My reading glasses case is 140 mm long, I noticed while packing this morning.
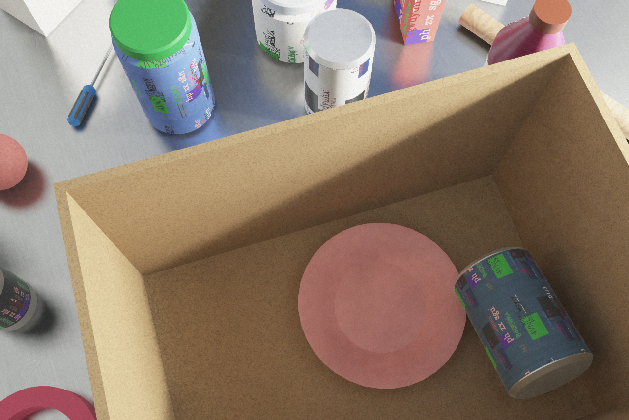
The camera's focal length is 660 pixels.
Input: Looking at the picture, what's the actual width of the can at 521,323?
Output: Something like 72 mm.
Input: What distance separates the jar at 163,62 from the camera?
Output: Roughly 575 mm from the viewpoint.
